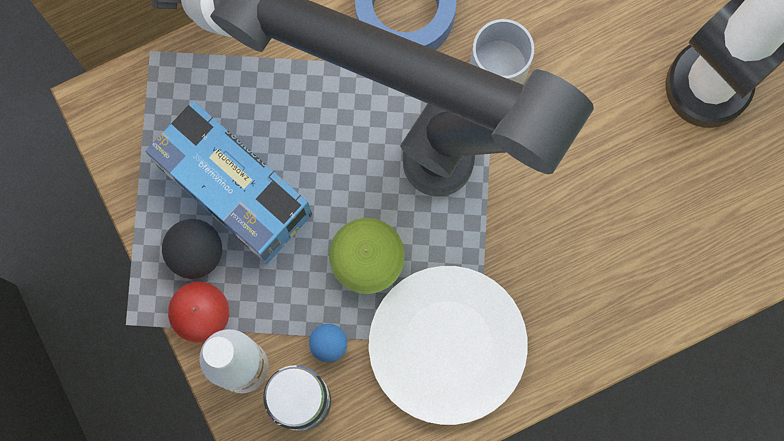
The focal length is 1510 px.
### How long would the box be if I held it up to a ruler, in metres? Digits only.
0.18

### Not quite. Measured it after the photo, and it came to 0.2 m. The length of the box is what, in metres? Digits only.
0.2

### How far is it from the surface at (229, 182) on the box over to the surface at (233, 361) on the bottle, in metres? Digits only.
0.26

